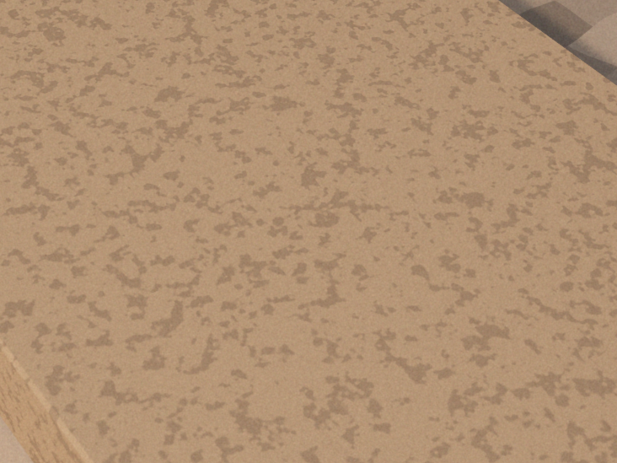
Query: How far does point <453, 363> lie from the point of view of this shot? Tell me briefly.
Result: Approximately 22.2 centimeters.
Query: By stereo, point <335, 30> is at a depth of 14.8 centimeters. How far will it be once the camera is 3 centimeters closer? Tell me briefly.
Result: Going by the figure you gave, it's 11.8 centimeters.
